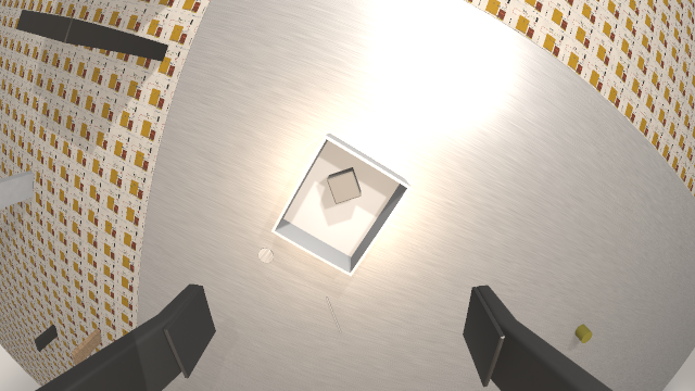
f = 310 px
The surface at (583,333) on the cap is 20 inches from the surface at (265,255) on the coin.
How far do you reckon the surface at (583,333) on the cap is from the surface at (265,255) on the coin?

20 inches.

